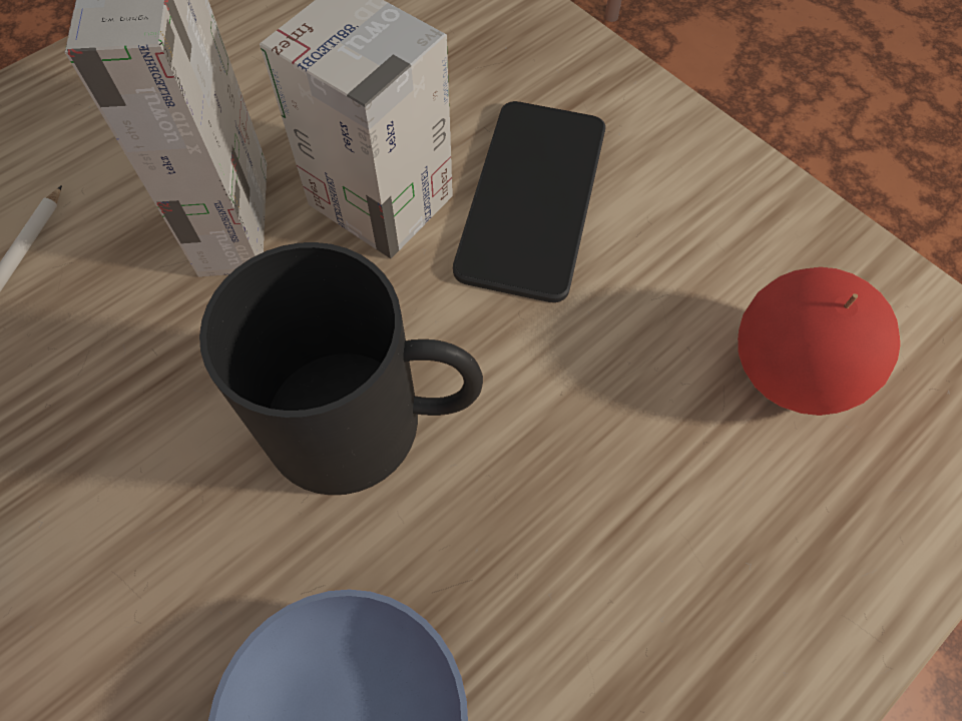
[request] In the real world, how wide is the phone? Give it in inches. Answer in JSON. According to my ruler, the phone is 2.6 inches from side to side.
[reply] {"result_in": 2.6}
